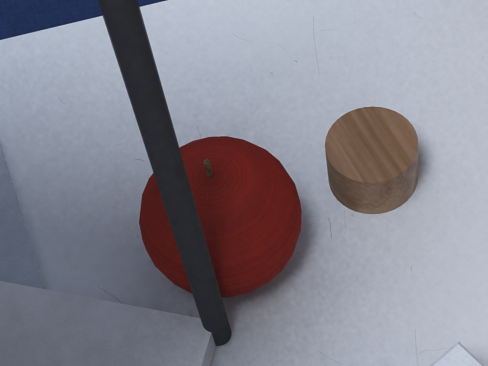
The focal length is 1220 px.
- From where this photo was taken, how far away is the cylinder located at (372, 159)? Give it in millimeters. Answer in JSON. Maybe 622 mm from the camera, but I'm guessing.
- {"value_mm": 537}
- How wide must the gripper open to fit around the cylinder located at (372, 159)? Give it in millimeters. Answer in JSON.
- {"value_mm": 40}
